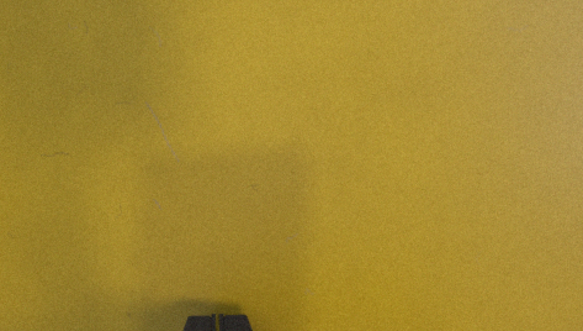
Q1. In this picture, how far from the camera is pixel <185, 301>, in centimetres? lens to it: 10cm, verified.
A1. The depth is 10cm.

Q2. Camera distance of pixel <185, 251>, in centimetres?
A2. The depth is 10cm.

